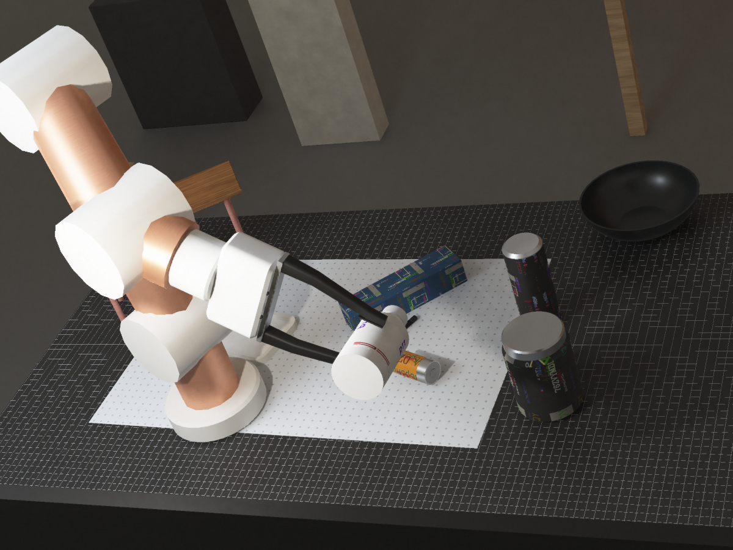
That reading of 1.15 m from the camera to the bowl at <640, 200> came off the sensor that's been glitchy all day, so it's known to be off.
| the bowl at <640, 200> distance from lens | 1.85 m |
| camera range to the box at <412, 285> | 1.79 m |
